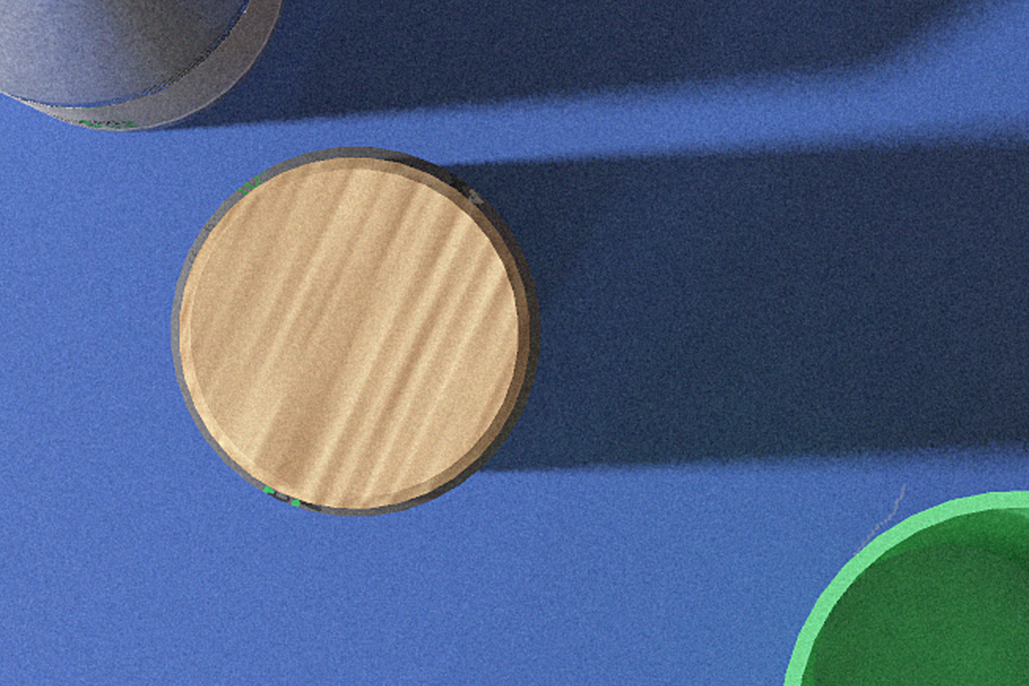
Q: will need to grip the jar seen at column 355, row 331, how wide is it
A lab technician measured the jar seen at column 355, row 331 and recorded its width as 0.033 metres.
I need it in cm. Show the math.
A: Actual size = 3.3 cm (your figure)
Answer: 3.3 cm
